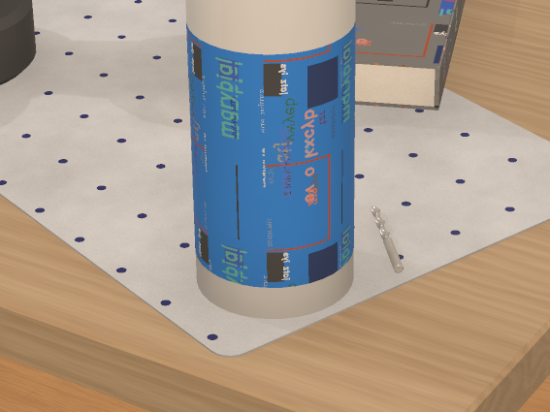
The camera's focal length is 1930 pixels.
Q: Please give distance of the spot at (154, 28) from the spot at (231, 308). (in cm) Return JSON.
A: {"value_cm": 28.4}
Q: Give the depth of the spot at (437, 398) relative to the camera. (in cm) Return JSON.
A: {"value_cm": 73.9}
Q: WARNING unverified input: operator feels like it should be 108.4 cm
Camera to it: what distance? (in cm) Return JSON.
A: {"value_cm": 73.9}
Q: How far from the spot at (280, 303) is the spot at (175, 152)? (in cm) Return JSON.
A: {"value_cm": 15.3}
